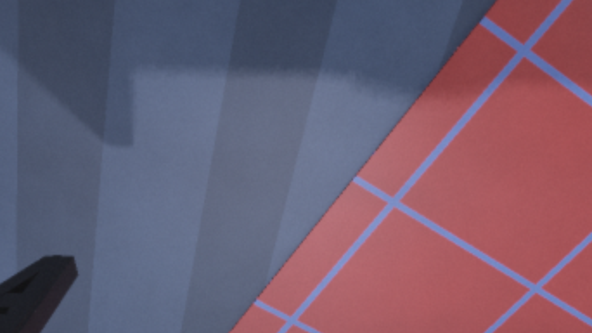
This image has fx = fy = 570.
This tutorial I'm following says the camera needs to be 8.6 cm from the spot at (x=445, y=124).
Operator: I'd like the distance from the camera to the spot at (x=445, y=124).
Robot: Estimated at 11.8 cm.
